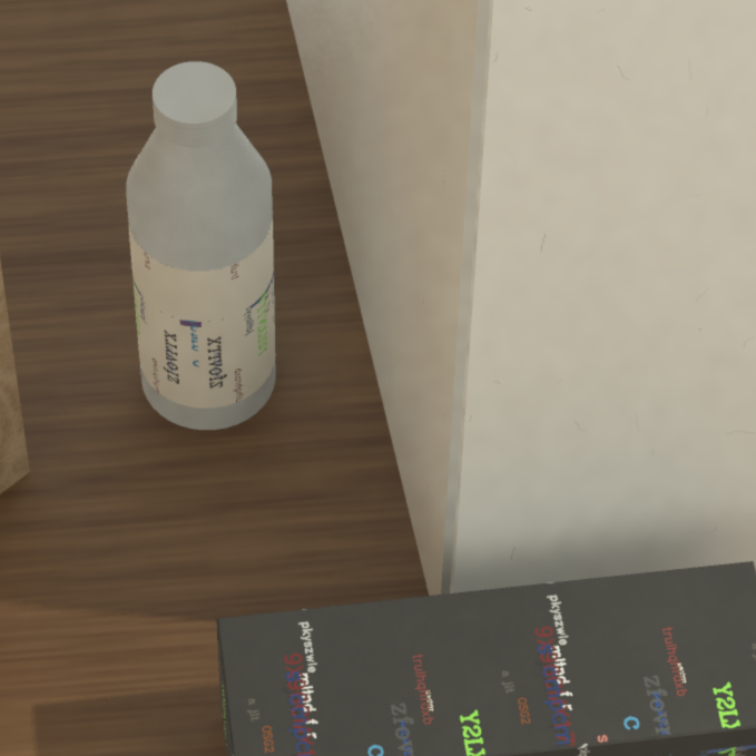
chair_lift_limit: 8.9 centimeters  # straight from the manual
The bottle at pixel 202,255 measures 5 centimeters across.
